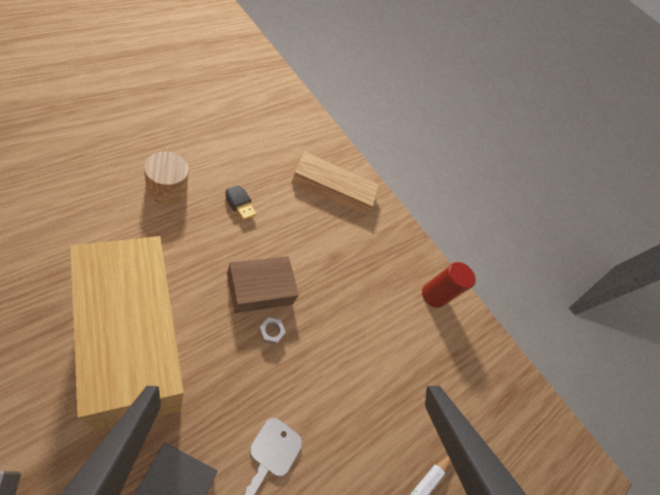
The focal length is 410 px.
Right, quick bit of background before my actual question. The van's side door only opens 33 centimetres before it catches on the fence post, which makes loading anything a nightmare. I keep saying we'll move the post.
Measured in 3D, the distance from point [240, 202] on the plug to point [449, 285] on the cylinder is 17 centimetres.
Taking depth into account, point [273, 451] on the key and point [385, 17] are 253 centimetres apart.
